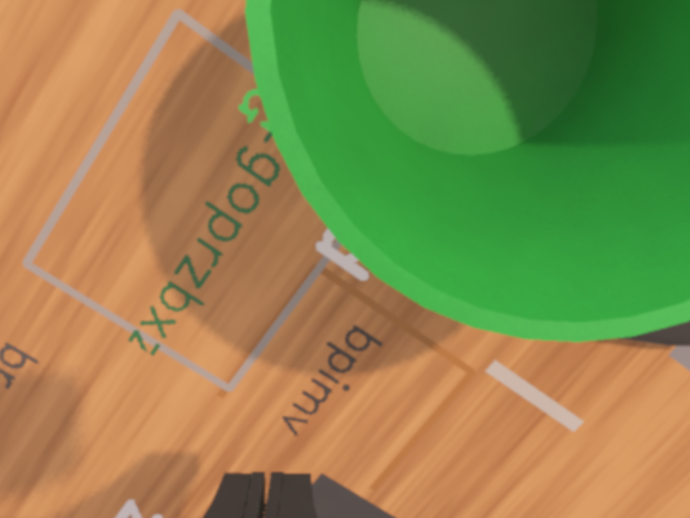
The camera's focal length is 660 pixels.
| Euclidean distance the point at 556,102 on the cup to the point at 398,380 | 83 mm |
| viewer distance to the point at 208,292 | 173 mm |
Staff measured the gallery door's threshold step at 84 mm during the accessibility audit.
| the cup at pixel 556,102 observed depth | 157 mm |
